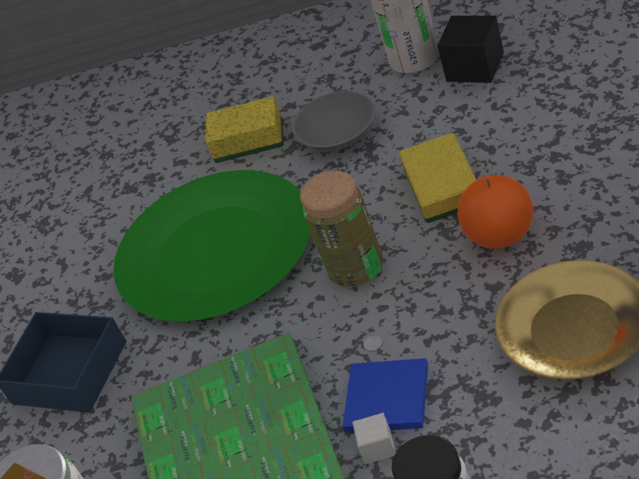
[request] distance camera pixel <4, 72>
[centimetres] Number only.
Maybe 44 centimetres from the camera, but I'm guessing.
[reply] 173.9
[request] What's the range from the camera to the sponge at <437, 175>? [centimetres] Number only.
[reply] 134.4
